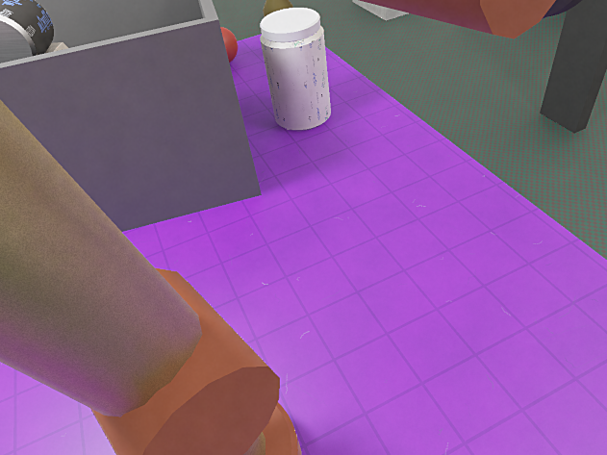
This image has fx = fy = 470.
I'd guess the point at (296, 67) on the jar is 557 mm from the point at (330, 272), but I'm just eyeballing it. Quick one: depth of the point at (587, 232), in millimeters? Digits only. 1397
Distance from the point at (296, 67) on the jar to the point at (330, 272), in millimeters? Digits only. 286
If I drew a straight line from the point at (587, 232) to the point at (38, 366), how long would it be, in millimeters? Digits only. 1554
